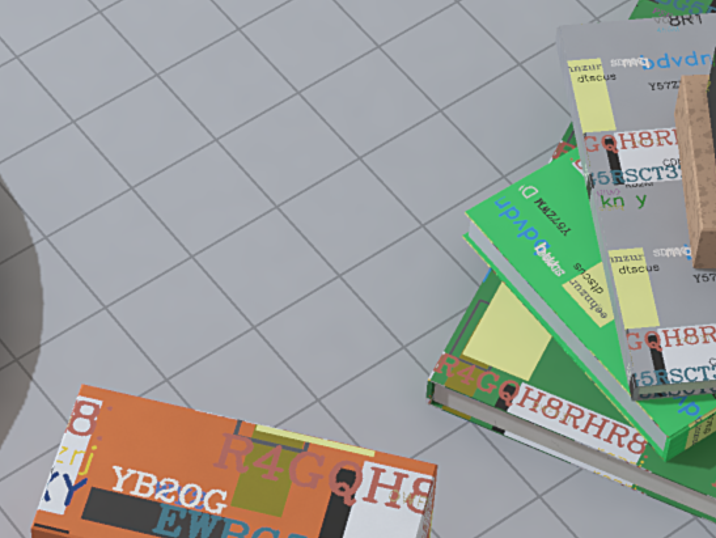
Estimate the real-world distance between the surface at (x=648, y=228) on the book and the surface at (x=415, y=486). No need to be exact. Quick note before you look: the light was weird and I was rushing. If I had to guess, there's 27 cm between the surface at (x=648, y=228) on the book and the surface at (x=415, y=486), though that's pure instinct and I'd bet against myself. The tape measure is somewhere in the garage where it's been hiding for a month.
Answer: 16 cm.
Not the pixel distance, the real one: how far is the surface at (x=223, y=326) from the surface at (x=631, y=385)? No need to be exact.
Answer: 17 cm.
